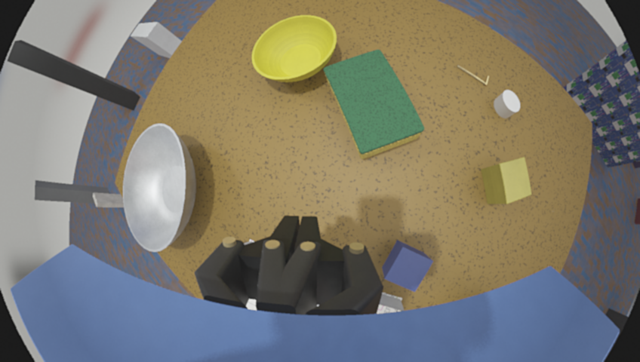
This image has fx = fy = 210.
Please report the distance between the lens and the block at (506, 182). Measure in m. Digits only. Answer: 0.153
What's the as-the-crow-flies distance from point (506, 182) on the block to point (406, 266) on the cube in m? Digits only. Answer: 0.136
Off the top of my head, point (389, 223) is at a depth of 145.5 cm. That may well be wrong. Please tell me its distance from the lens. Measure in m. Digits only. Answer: 0.216
